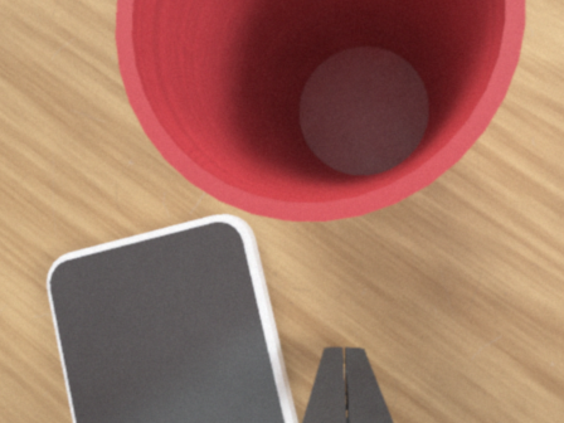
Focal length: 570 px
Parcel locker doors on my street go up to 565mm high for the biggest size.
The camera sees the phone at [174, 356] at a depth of 187mm.
